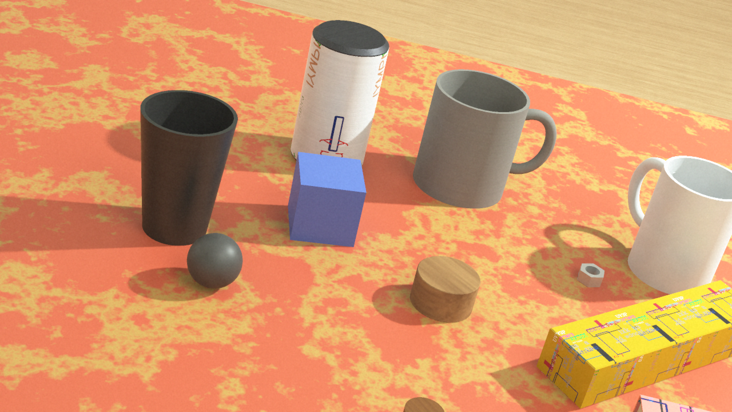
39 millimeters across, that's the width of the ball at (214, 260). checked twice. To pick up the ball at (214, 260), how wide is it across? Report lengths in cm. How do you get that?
True span ≈ 3.9 cm (from the question)
No estimate is needed, so the answer is 3.9 cm.
